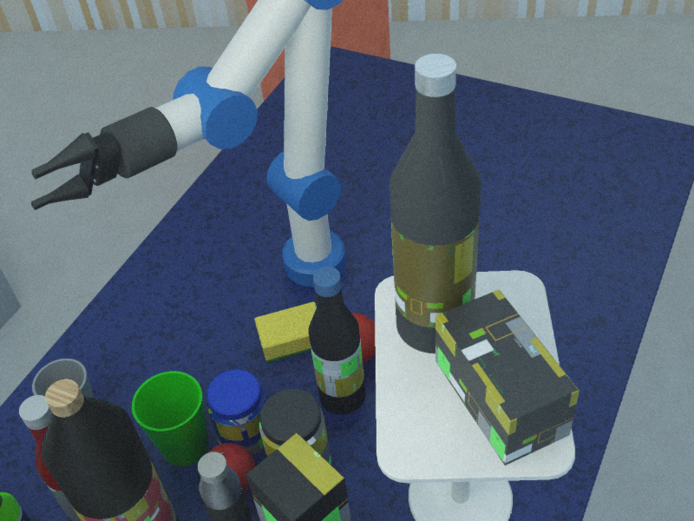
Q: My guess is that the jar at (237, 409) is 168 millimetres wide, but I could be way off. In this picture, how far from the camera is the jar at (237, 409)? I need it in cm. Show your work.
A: True size ≈ 6.0 cm
Edge pixels: (208, 412), (259, 412)
Apparent size = 259 - 208 = 51 px
Focal length ≈ 870 px
Depth = focal length · true size / apparent size = 870 · 6.0 / 51 = 102.4 cm
